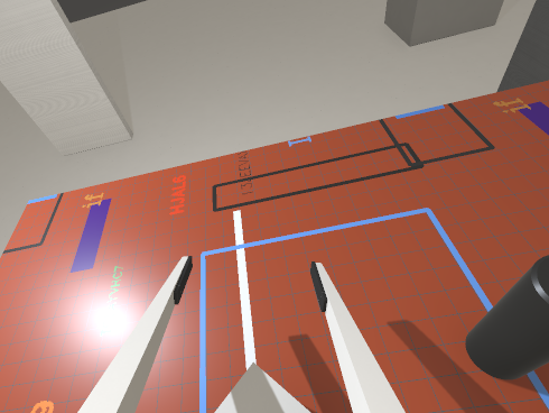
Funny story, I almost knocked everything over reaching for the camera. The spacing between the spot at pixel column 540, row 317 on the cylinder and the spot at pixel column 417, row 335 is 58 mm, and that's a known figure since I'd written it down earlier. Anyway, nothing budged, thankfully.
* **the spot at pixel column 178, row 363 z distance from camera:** 149 mm
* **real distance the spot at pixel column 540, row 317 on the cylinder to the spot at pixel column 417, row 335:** 58 mm
